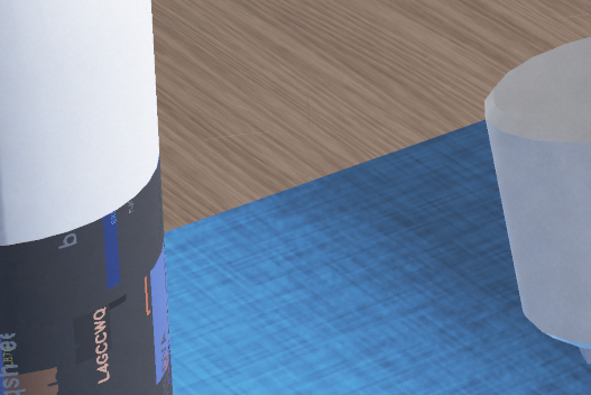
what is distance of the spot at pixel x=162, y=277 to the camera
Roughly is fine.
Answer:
About 68 cm.
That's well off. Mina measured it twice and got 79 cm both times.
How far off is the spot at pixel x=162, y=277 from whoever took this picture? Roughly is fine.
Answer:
79 cm.
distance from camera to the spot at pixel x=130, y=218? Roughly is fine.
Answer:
About 76 cm.
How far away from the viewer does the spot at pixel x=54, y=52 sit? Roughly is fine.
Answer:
About 73 cm.
